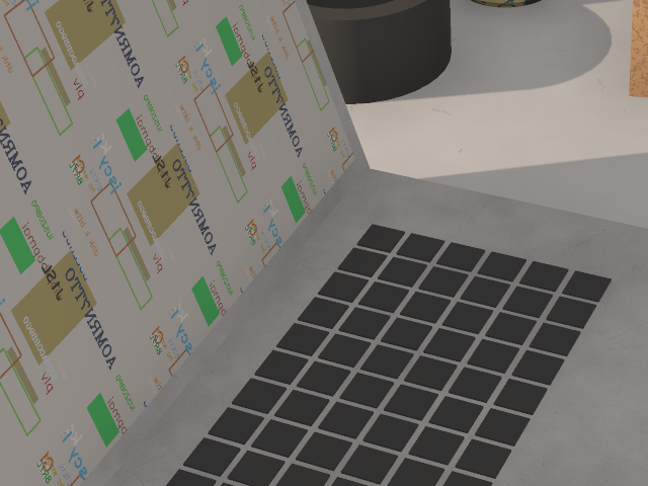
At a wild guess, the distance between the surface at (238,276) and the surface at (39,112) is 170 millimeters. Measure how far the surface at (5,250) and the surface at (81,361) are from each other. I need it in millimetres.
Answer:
56
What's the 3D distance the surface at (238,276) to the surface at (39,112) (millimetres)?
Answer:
132
